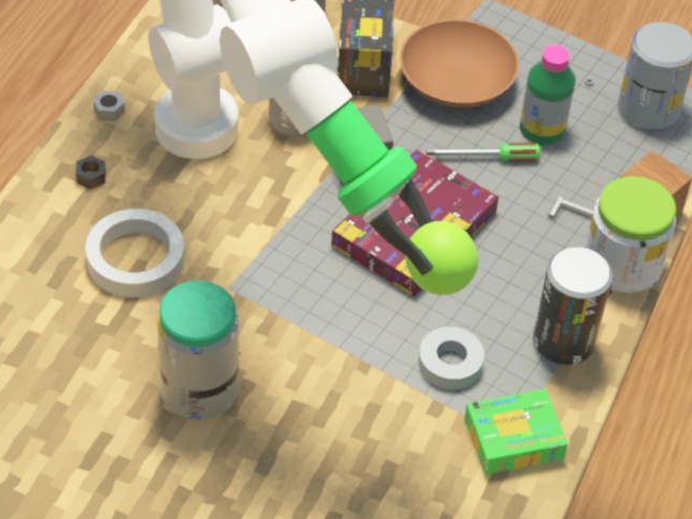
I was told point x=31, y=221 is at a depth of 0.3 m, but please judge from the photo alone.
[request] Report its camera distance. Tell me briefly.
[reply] Its depth is about 2 m.
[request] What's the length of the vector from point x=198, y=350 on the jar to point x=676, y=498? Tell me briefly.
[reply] That's roughly 1.4 m.
